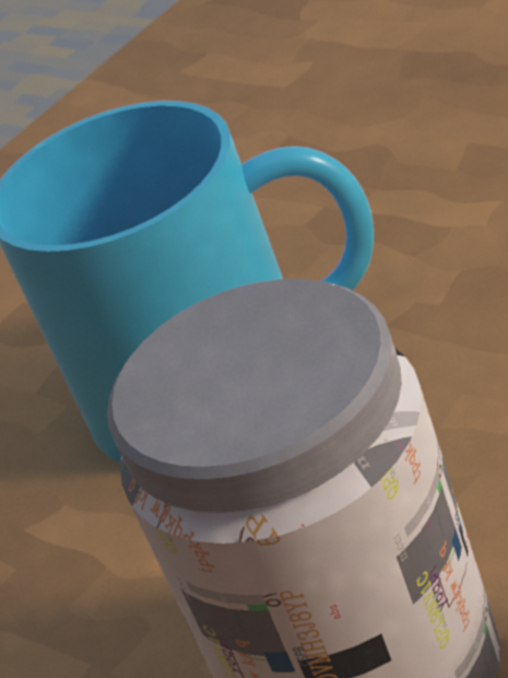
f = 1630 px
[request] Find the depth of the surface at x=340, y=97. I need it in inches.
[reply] 28.9 inches.
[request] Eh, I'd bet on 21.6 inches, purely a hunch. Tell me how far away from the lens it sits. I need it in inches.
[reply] 28.9 inches.
